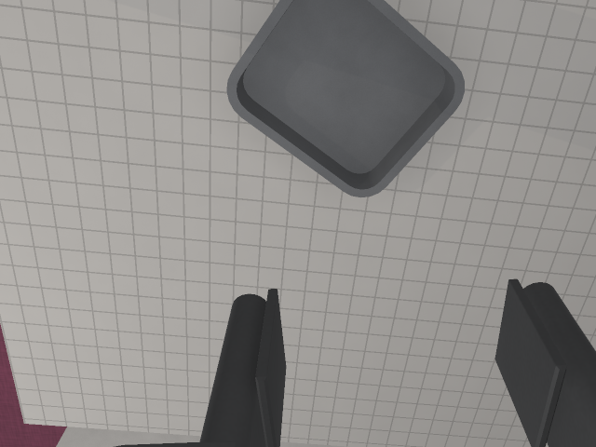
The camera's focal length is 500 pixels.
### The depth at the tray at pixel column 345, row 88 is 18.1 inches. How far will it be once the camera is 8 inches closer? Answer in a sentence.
That comes to 10.1 inches.

